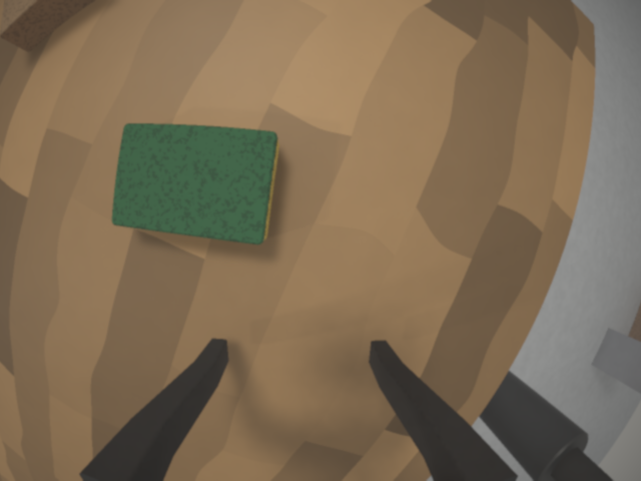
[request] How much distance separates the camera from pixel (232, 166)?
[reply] Looks like 13.6 cm.
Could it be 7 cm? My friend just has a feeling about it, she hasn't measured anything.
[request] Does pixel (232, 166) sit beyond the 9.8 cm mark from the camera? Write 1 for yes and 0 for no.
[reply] 1
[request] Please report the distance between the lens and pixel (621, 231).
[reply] I'd estimate 122.5 cm.
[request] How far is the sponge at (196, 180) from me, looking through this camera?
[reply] I'd say 13.5 cm.
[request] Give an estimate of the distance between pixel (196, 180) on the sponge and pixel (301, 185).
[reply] Somewhere around 5.8 cm.
